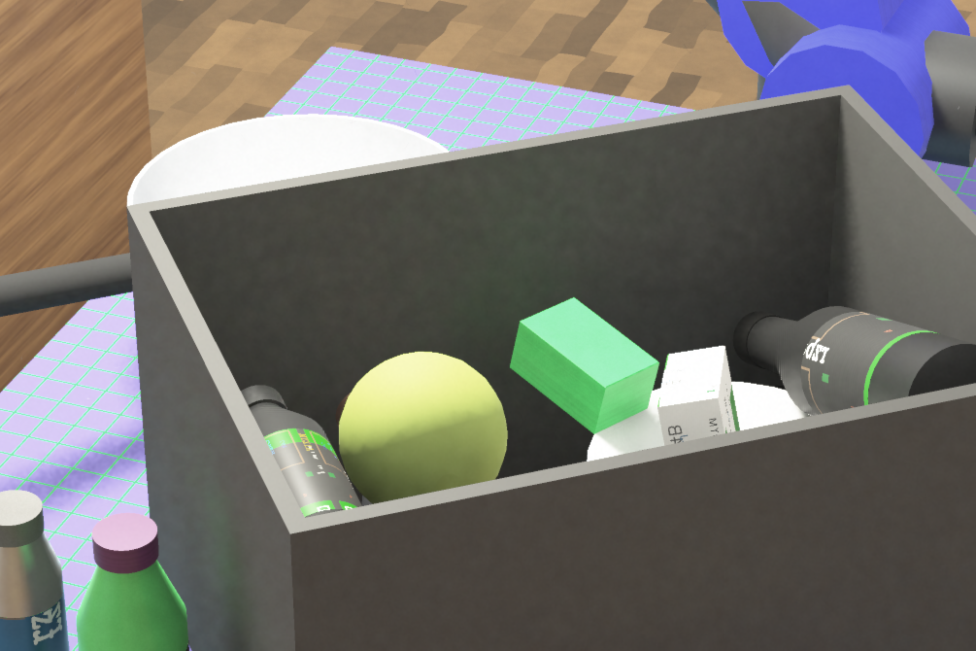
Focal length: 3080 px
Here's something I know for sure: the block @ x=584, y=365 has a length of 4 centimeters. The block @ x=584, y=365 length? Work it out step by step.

Physical size ≈ 4.0 cm, as given
So the length is 4.0 cm.
